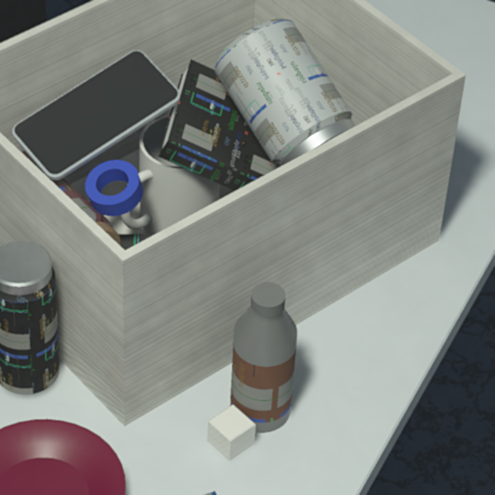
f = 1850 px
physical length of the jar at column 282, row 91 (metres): 0.13
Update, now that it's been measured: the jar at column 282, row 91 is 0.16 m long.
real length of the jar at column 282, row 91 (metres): 0.16
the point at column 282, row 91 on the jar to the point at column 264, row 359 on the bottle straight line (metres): 0.33
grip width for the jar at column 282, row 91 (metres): 0.11
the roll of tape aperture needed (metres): 0.06
